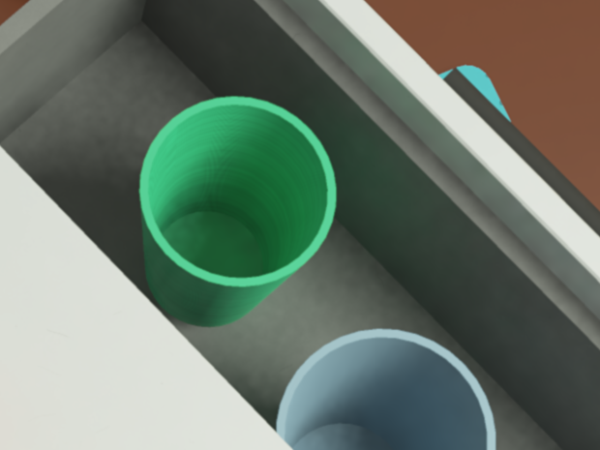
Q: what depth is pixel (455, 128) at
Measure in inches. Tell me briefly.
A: Roughly 37.1 inches from the viewpoint.
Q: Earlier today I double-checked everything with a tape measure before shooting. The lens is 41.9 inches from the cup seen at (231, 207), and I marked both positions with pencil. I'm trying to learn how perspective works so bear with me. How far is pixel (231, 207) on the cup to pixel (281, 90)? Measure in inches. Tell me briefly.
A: It comes to 2.5 inches.
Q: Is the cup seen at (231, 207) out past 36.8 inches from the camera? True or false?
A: true
